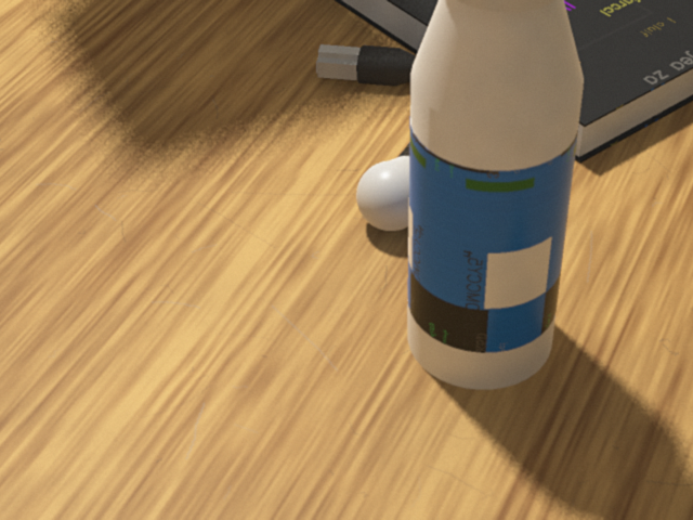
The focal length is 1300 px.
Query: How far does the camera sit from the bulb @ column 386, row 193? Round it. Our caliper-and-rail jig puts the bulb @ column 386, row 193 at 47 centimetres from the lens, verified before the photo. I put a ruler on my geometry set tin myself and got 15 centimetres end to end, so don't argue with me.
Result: 47 centimetres
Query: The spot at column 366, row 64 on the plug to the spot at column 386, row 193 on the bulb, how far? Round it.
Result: roughly 10 centimetres
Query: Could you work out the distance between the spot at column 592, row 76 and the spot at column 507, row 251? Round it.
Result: roughly 17 centimetres
